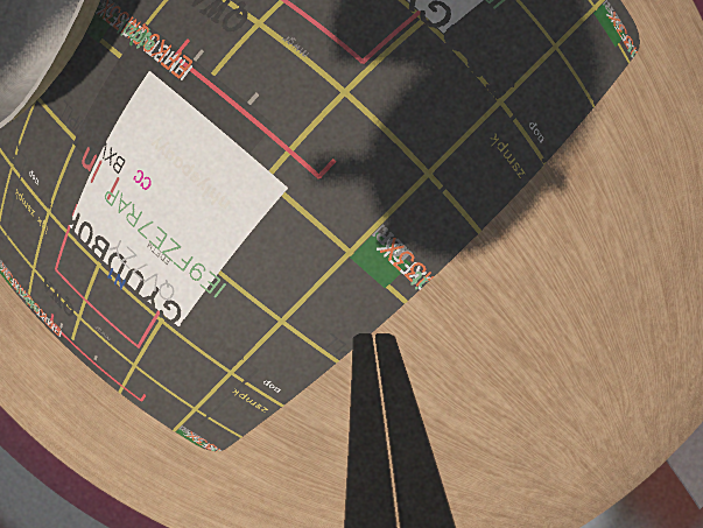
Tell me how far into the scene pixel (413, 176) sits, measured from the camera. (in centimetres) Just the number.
13.7
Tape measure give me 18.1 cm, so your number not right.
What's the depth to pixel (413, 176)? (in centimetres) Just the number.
18.1
